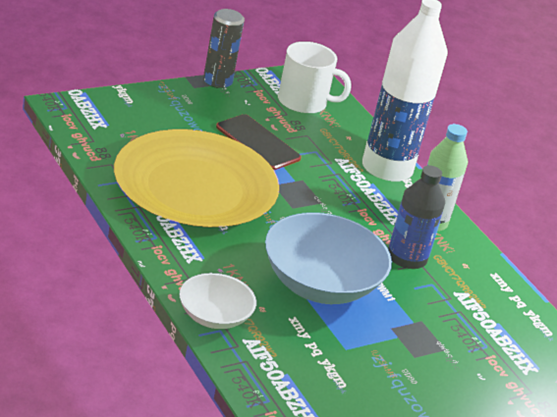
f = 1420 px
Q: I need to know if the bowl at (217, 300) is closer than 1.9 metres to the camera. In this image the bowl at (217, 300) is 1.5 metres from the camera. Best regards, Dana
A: yes
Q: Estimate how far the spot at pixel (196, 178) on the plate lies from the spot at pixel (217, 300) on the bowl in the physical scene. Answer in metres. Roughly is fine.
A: I get 0.2 metres.
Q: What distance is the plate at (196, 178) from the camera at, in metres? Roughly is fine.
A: 1.7 metres from the camera.
